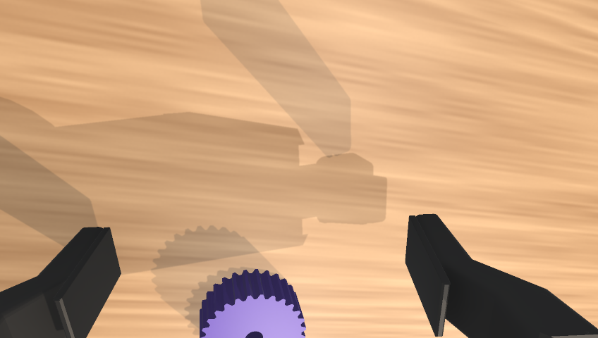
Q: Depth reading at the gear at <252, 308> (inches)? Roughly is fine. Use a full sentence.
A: The distance between the lens and the gear at <252, 308> is 5 inches.
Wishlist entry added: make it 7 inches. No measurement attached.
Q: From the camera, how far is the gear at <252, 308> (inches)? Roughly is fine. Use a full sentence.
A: The camera is separated from the gear at <252, 308> by 5 inches.
